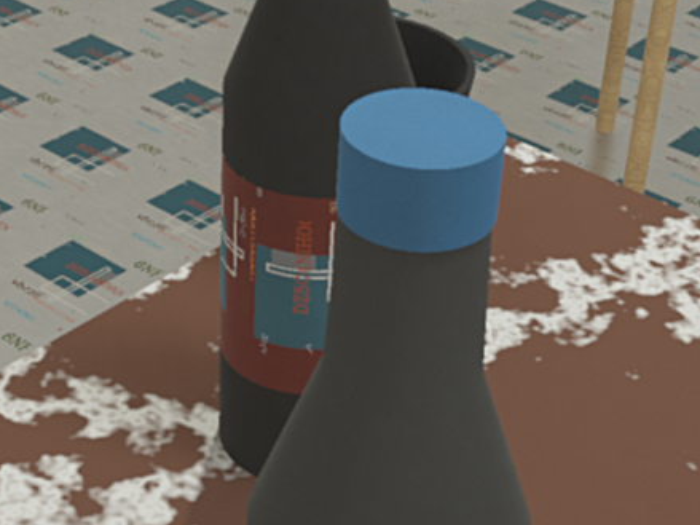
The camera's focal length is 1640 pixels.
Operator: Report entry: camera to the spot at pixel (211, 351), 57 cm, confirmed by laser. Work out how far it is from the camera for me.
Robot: 57 cm
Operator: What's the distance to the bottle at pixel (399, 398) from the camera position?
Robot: roughly 28.4 cm
